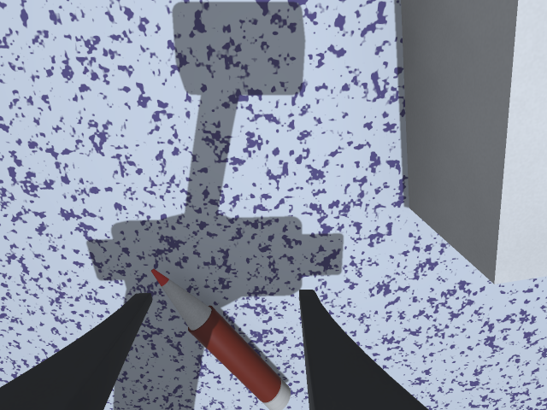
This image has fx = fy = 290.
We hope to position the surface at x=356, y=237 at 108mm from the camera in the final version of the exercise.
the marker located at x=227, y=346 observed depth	155mm
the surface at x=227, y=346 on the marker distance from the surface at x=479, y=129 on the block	145mm
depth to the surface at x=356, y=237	147mm
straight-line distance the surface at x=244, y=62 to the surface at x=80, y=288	145mm
